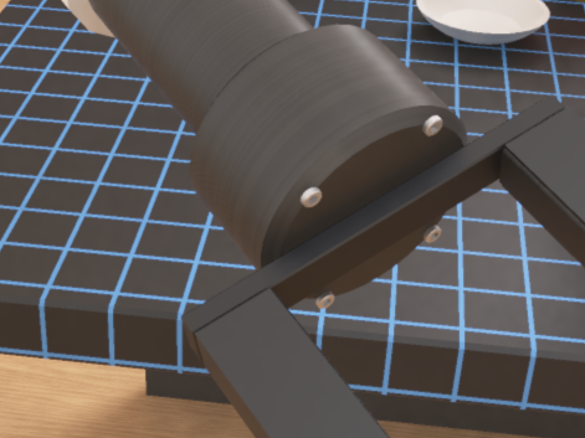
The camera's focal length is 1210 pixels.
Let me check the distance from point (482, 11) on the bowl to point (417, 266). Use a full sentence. The 3D distance between point (482, 11) on the bowl and point (417, 266) comes to 10.9 in.
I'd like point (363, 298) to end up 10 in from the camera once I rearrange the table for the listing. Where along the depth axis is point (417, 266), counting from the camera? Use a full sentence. The distance between the lens and point (417, 266) is 19.8 in.
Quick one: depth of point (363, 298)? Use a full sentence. Point (363, 298) has a depth from the camera of 18.9 in.
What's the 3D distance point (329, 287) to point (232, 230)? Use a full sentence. Point (329, 287) and point (232, 230) are 1.2 in apart.
